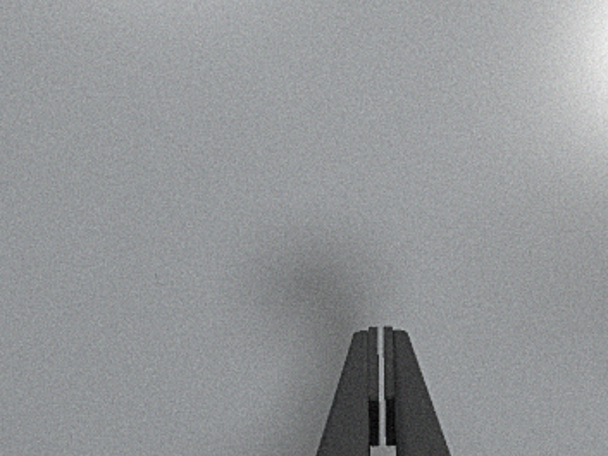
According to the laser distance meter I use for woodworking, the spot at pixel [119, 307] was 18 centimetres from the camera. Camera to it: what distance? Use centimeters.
18 centimetres
